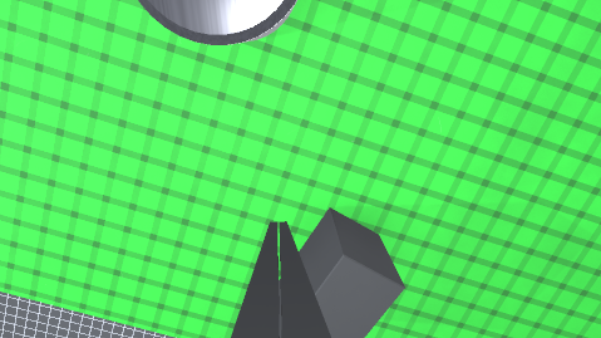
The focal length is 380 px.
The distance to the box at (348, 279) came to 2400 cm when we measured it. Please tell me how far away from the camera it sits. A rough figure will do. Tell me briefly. 2400 cm can't be right. It looks like about 24 cm.
